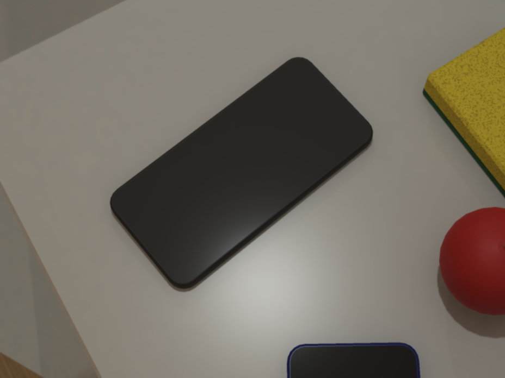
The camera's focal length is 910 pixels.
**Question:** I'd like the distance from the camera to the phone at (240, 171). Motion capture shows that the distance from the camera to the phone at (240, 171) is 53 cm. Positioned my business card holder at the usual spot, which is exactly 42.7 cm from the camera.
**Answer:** 53 cm

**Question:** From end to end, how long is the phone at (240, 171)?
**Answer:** Approx. 14.9 cm

